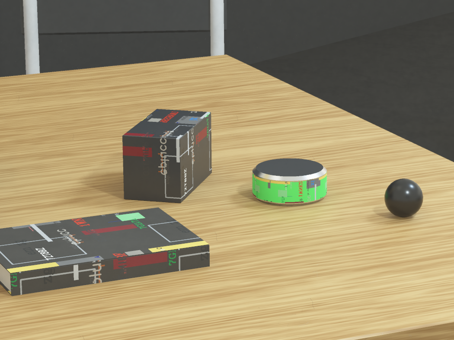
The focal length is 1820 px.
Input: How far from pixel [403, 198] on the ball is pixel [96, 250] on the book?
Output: 1.2 feet.
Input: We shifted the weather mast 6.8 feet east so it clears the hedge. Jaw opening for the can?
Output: 0.3 feet.
